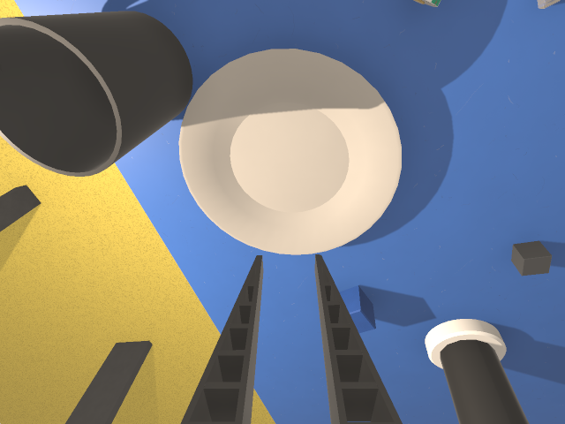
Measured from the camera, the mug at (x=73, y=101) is 9.6 inches away.
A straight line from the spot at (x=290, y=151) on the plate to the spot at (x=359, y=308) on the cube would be 7.6 inches long.
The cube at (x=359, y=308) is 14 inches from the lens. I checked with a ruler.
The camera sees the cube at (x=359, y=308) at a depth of 14 inches.
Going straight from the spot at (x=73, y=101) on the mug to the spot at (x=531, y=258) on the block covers 17.1 inches.
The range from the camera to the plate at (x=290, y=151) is 11.5 inches.
